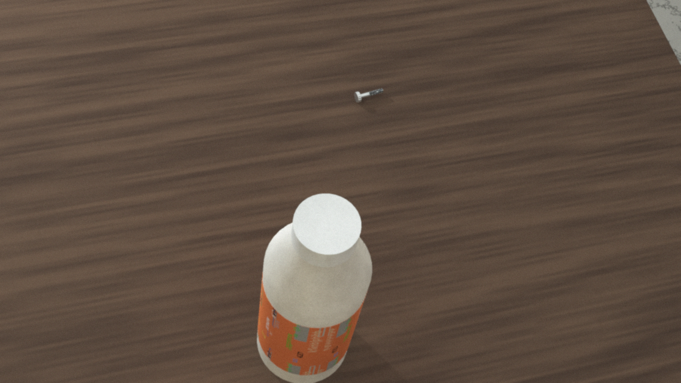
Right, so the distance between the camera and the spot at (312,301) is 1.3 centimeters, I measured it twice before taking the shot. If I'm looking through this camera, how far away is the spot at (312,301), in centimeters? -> It looks closer to 42 centimeters, so I'd double-check that 1.3 centimeters.
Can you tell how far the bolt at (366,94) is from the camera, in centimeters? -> Maybe 60.8 centimeters.
